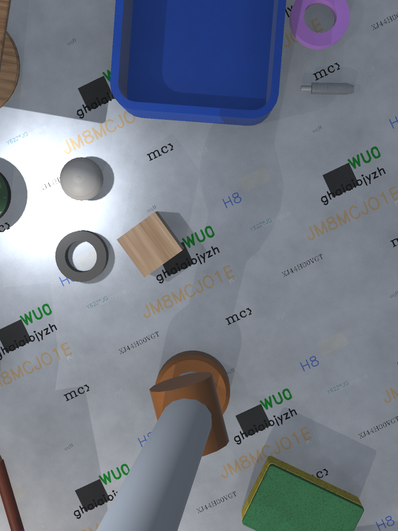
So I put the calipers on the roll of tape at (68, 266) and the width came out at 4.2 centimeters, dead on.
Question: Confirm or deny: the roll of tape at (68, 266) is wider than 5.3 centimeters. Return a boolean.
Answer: False

